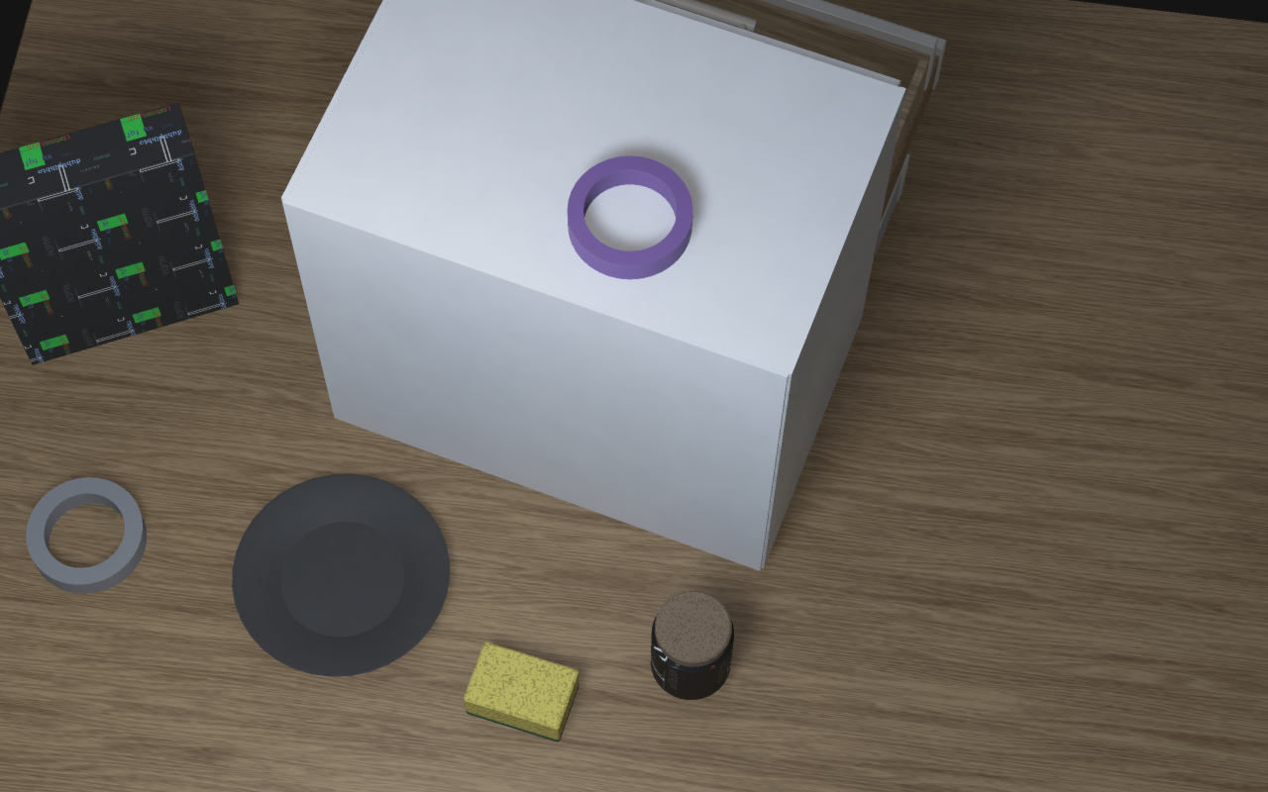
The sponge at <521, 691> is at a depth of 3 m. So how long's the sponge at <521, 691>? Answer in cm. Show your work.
Distance from the camera ≈ 300.0 cm (from the question)
Edges: (472, 676), (570, 707)
Apparent span = sqrt((570 - 472)^2 + (707 - 676)^2) = 103 px
Focal length ≈ 2510 px
Real span = distance from the camera * apparent span / focal length = 300.0 * 103 / 2510 = 12.3 cm
